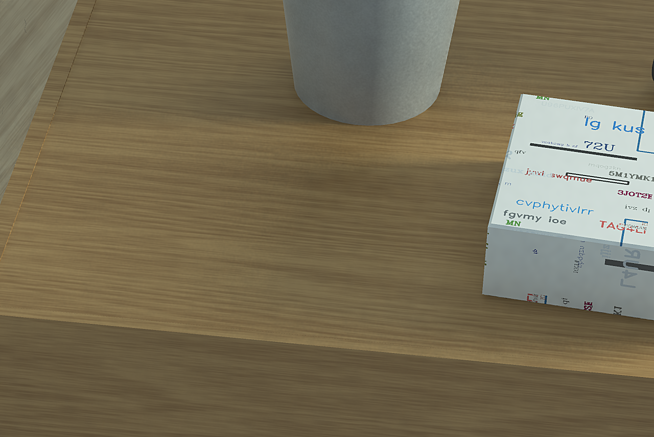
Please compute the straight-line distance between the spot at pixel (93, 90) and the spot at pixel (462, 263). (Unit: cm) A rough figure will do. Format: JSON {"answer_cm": 15}
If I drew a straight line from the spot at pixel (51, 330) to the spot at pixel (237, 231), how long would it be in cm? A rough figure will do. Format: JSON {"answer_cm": 7}
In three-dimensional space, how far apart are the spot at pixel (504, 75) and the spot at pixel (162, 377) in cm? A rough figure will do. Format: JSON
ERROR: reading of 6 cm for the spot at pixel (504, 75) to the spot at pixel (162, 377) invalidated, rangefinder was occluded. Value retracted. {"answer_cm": 17}
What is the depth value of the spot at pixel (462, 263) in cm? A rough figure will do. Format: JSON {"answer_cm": 70}
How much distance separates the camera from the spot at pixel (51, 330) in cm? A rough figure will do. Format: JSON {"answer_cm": 68}
